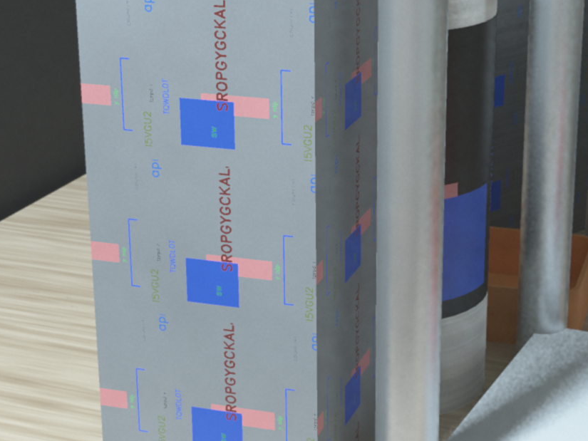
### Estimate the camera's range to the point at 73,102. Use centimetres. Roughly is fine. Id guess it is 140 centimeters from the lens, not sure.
89

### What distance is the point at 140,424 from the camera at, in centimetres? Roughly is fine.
52

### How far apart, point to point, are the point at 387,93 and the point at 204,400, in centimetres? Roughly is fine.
12

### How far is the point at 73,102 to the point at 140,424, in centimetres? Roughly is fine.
41

